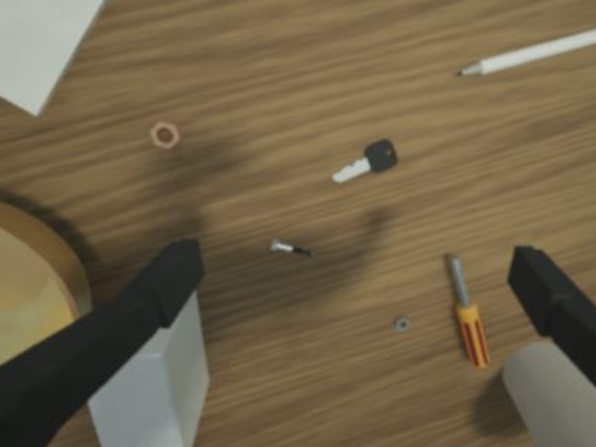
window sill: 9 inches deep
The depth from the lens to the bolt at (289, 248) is 9 inches.
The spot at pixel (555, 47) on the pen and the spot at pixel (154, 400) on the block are 12 inches apart.
